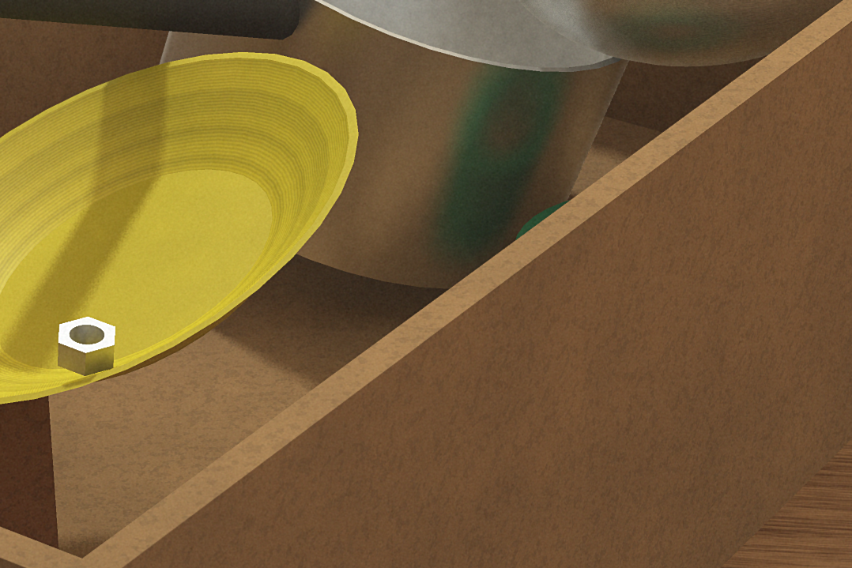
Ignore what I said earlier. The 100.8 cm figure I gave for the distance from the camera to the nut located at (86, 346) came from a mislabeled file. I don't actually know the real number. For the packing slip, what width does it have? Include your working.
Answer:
Depth ≈ 86.9 cm
Opposite edges: (59, 345), (114, 347)
Size in the image = √((114 − 59)² + (347 − 345)²) = 55 px
Focal length ≈ 3020 px
Physical size = depth × size in the image / focal length = 86.9 × 55 / 3020 = 1.6 cm
